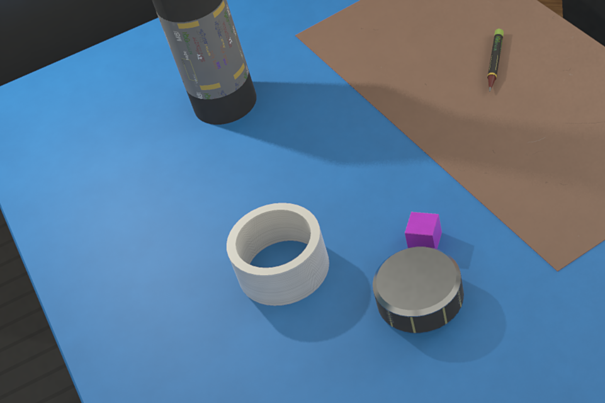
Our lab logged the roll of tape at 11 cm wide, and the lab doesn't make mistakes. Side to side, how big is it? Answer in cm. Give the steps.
Actual size = 11.0 cm (your figure)
So the width is 11.0 cm.
